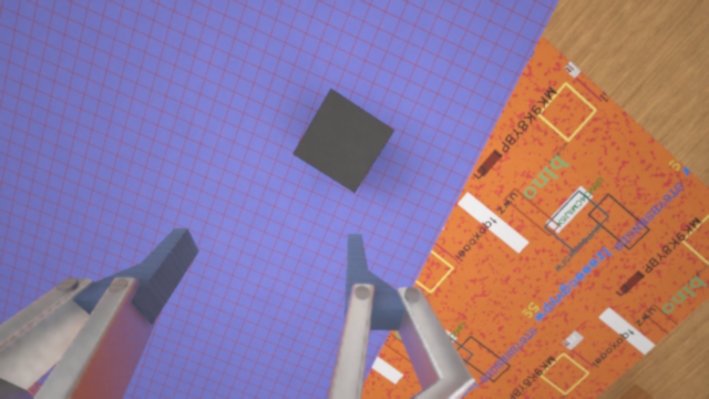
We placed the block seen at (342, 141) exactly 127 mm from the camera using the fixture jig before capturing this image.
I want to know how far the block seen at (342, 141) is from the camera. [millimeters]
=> 127
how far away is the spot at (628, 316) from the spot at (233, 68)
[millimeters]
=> 308
